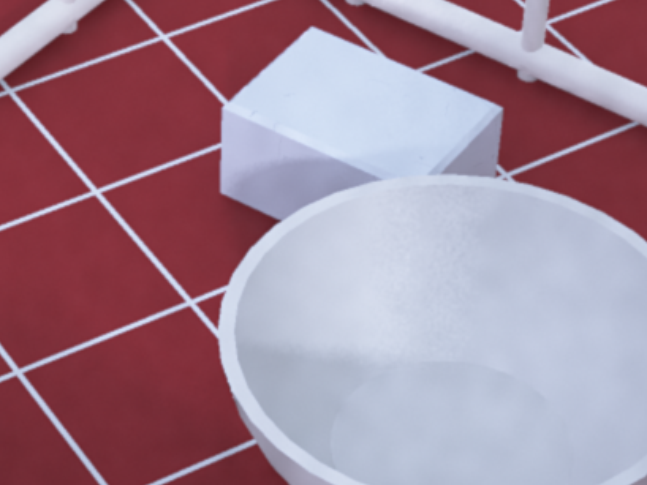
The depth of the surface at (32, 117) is 57 cm.
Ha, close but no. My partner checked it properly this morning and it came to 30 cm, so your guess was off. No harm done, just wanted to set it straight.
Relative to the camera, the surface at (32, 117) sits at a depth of 30 cm.
